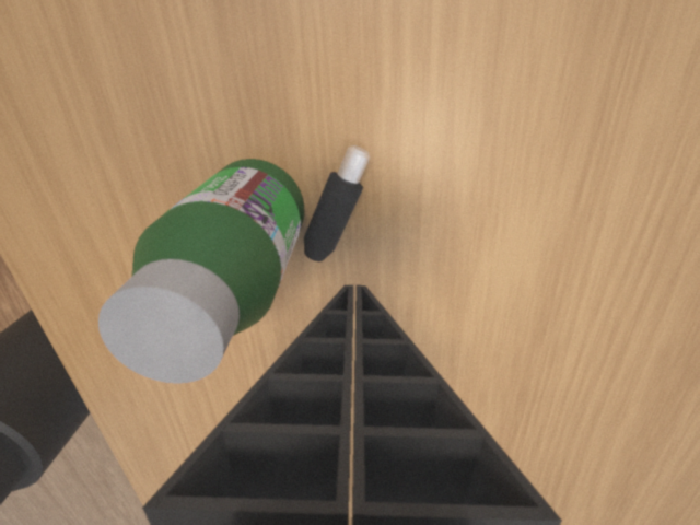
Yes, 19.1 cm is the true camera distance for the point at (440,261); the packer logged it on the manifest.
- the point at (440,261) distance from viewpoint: 19.1 cm
